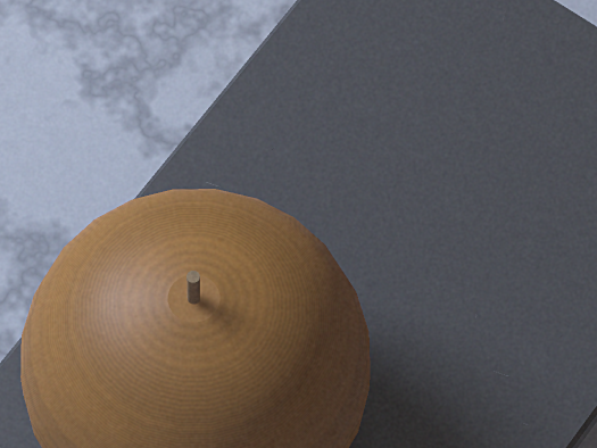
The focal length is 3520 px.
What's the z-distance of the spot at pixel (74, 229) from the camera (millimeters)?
818 millimetres
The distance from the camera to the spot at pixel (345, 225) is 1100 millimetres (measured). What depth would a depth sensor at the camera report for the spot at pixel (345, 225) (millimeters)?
1100 millimetres
